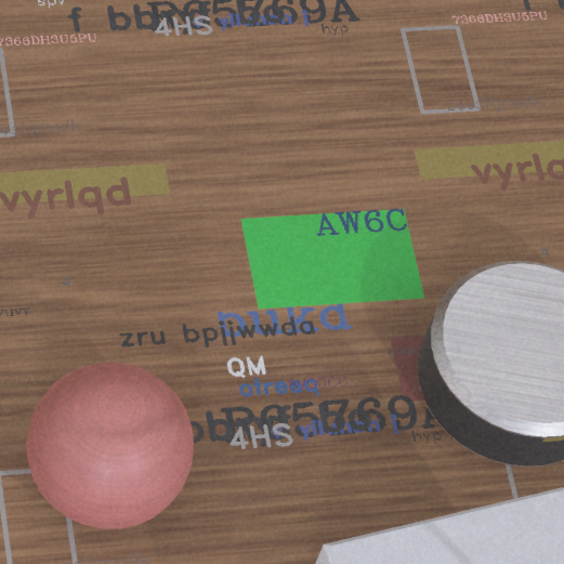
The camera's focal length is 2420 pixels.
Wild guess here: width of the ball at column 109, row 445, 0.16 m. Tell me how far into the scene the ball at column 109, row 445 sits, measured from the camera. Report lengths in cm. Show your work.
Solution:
True span ≈ 6.5 cm
Edge pixels: (27, 446), (193, 446)
Span in pixels = 193 - 27 = 166 px
Distance from the camera = focal length * true span / span in pixels = 2420 * 6.5 / 166 = 94.8 cm
